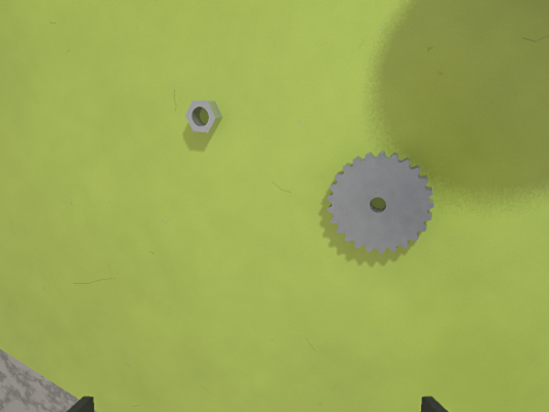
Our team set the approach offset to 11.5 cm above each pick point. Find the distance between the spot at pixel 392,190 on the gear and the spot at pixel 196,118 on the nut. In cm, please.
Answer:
11.1cm
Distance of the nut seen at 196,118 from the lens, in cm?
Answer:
22.4cm
